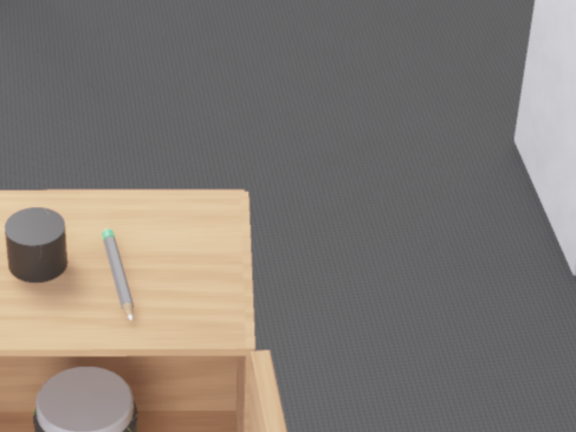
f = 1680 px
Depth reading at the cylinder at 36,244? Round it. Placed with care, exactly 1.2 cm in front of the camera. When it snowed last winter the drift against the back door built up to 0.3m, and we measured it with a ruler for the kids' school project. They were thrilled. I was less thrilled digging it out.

Roughly 1.2m. The 1.2 cm figure must have the wrong number or unit.

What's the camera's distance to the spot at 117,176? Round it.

Close to 3.2m.

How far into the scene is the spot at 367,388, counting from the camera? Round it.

Depth: 2.8m.

